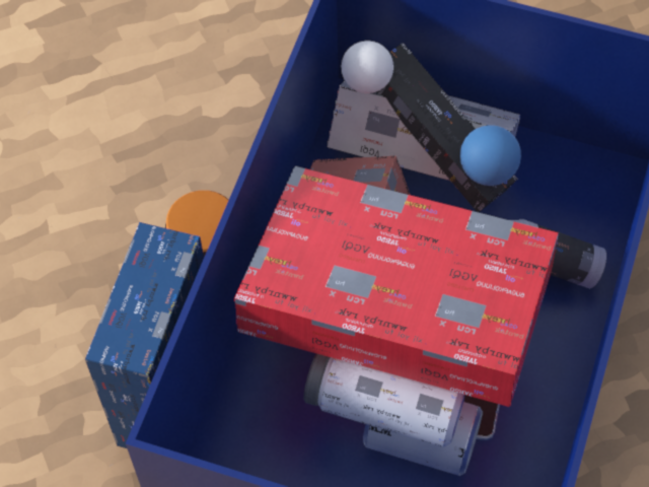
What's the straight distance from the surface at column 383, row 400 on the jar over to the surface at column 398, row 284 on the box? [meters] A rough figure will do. 0.1
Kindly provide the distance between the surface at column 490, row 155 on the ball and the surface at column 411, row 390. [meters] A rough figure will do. 0.3
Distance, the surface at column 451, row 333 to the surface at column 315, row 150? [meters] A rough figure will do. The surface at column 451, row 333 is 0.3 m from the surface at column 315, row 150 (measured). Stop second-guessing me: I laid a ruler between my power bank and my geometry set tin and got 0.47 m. 0.3
